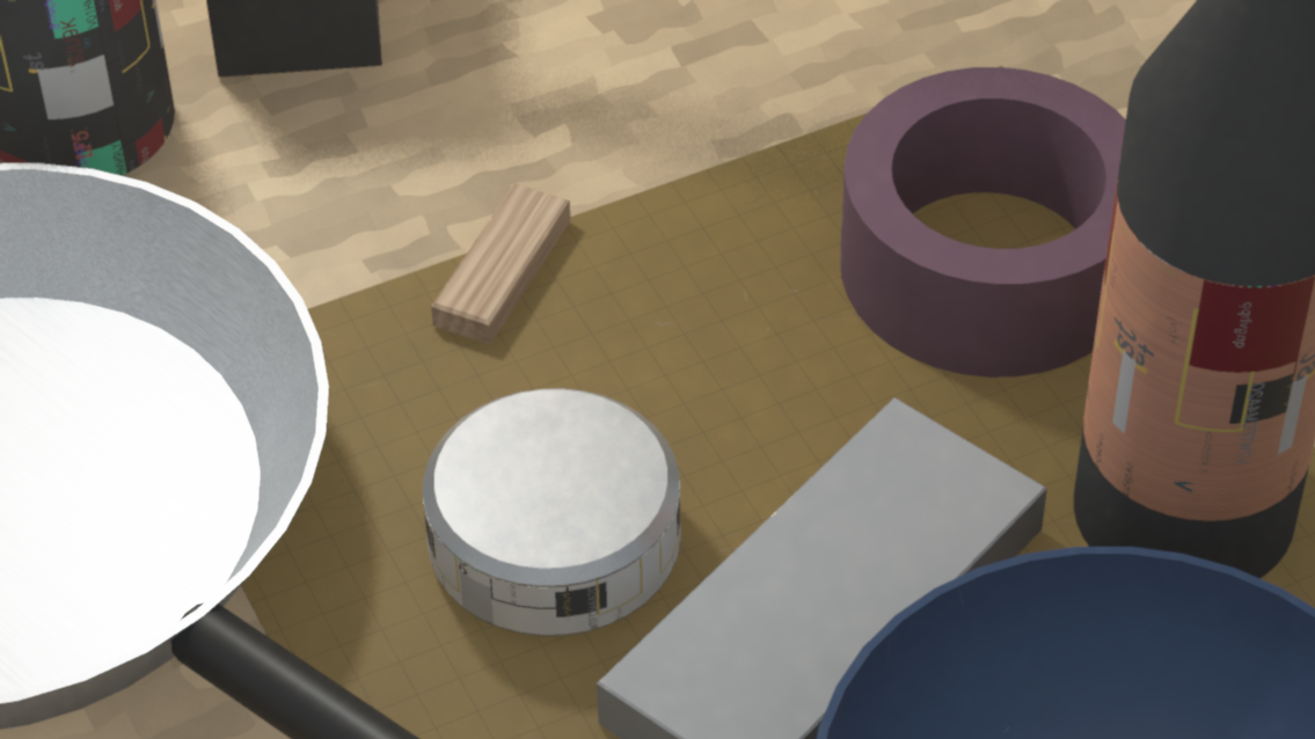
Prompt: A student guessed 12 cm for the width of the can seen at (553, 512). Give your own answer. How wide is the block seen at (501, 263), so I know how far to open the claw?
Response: 2.6 cm

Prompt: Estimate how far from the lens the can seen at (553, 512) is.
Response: 103.9 cm

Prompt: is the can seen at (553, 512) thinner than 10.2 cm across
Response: yes

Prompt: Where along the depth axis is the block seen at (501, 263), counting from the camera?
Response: 114.3 cm

